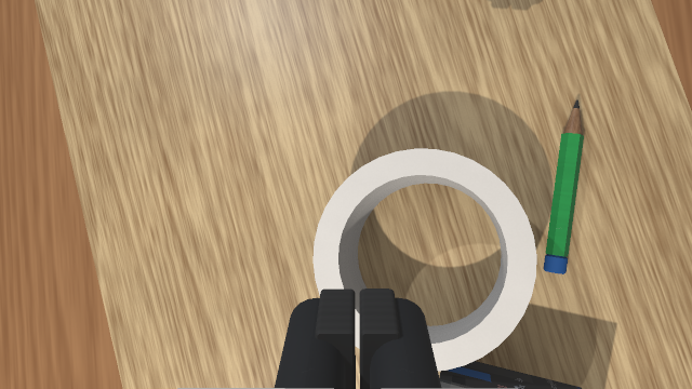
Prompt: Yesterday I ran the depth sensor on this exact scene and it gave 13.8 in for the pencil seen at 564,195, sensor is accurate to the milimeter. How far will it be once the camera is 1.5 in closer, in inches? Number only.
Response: 12.3

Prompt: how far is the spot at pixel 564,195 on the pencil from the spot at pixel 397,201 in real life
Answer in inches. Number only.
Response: 4.2

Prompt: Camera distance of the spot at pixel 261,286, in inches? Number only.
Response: 15.8

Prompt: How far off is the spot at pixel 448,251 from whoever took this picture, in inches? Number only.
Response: 14.8

